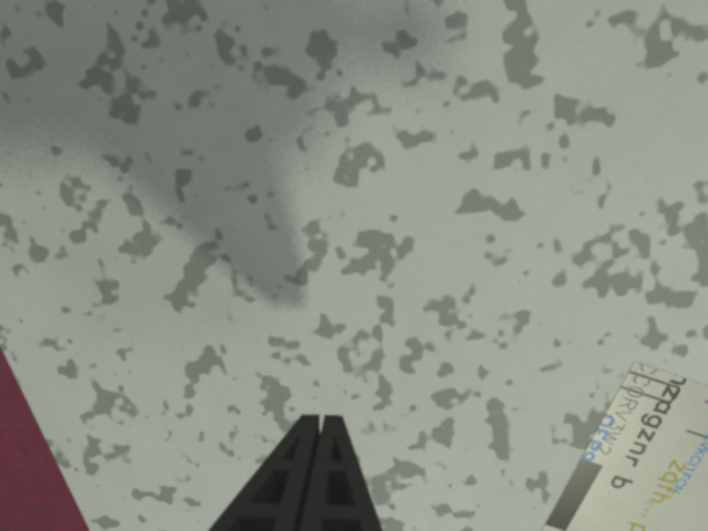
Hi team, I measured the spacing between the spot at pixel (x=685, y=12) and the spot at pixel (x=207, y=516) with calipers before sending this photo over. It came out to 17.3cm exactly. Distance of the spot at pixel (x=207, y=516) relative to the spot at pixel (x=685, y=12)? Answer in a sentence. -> The spot at pixel (x=685, y=12) and the spot at pixel (x=207, y=516) are 17.3cm apart.
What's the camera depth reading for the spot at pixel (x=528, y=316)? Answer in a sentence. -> The spot at pixel (x=528, y=316) is at a depth of 13.1cm.
